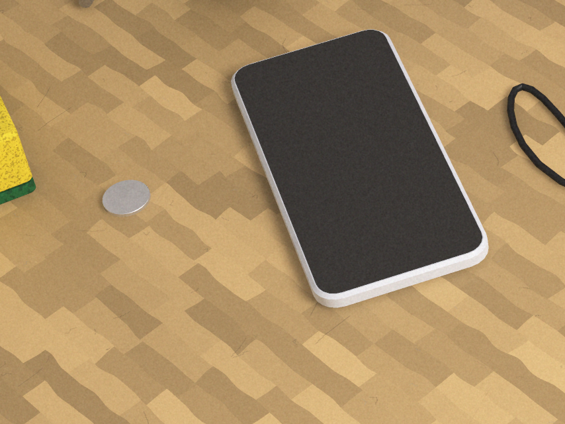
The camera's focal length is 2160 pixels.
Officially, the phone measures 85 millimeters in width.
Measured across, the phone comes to 85 millimeters.
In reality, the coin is 23 millimeters wide.
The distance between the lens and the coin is 1050 millimeters.
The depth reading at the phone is 1036 millimeters.
